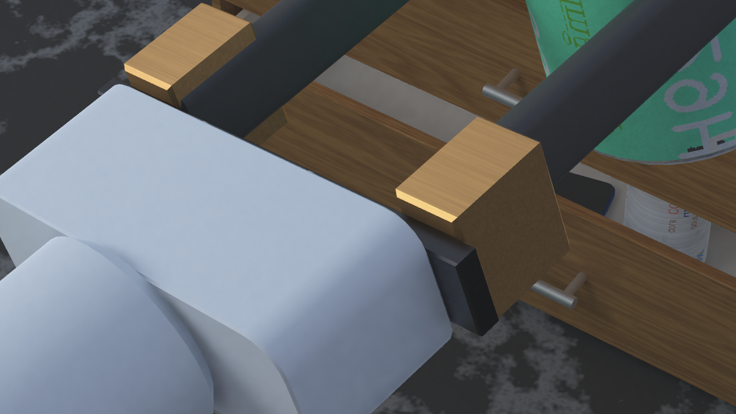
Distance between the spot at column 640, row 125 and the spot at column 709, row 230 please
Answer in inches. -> approximately 51.9 inches
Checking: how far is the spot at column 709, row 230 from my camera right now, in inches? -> approximately 71 inches
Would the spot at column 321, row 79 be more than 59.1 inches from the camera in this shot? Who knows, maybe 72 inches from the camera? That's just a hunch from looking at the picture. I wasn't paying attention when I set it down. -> yes
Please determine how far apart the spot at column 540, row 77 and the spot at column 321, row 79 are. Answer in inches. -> approximately 14.7 inches
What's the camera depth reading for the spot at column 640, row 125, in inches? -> approximately 20 inches
